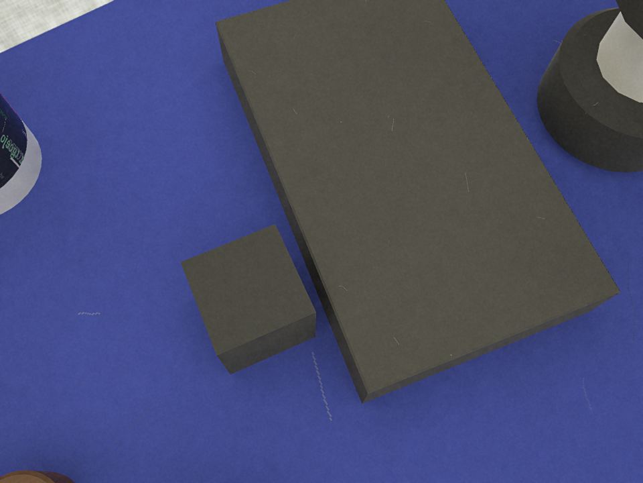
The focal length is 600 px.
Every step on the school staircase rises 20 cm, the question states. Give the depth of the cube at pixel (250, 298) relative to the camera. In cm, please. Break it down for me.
Physical span ≈ 3.6 cm
Edges: (203, 319), (300, 279)
Span in the image = sqrt((300 - 203)^2 + (319 - 279)^2) = 105 px
Depth = focal length * physical span / span in the image = 600 * 3.6 / 105 = 20.6 cm
